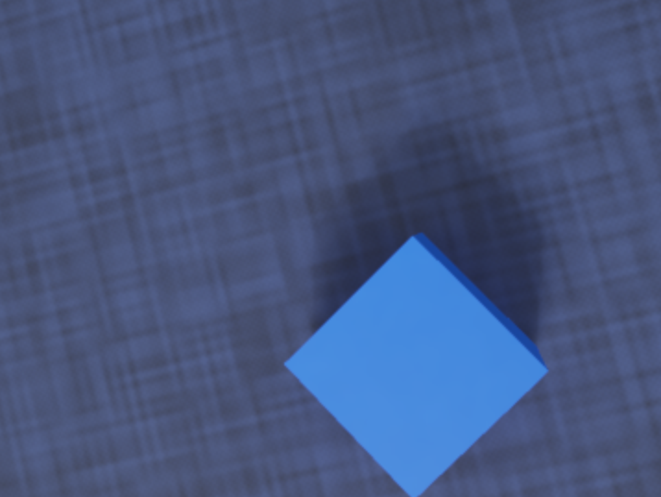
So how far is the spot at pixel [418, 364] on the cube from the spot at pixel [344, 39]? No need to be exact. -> The distance is about 0.08 meters.
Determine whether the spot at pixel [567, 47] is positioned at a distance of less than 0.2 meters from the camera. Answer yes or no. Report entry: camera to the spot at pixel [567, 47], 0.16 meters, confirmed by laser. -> Yes.
